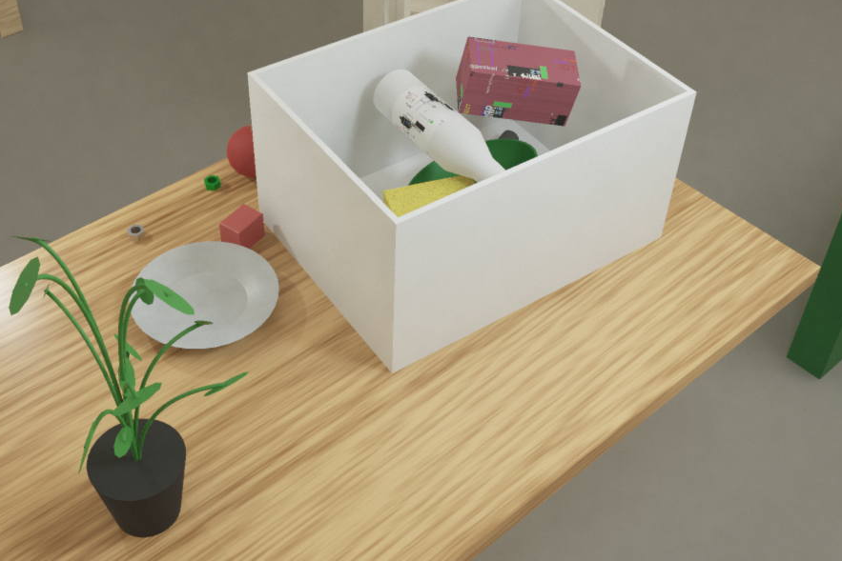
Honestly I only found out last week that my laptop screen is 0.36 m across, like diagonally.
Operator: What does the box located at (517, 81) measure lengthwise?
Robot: 0.14 m
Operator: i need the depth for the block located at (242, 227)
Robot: 1.3 m
